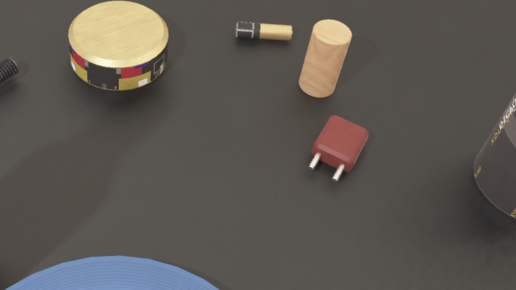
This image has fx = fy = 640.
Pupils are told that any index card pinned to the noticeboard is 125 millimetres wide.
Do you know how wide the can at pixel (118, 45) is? 81 millimetres.
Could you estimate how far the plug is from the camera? 484 millimetres.
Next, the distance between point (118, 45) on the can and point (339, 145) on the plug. 192 millimetres.
